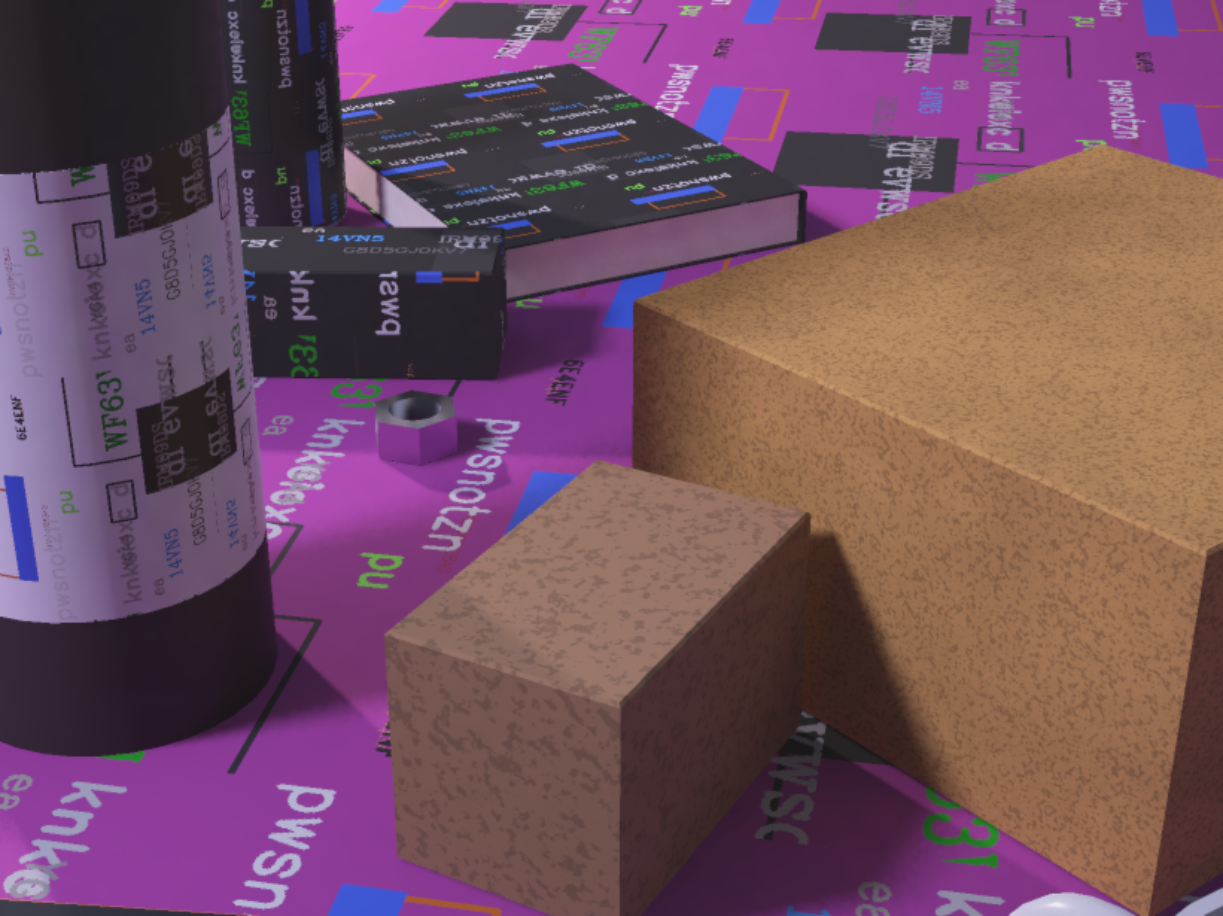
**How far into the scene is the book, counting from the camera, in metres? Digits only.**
0.828

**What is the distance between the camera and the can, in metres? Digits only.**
0.798

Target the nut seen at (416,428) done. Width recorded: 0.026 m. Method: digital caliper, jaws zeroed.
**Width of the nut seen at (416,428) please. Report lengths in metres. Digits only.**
0.026

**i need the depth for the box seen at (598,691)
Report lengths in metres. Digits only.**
0.425

